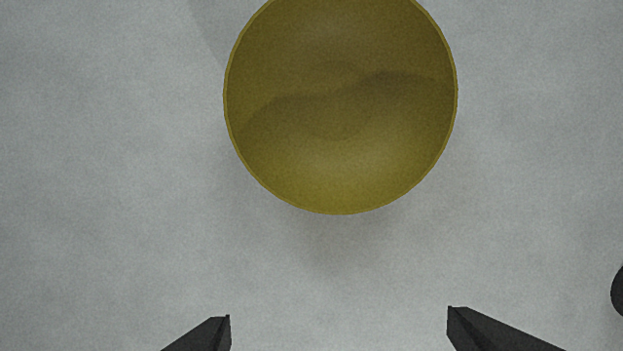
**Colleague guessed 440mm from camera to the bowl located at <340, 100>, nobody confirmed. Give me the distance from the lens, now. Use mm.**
369mm.

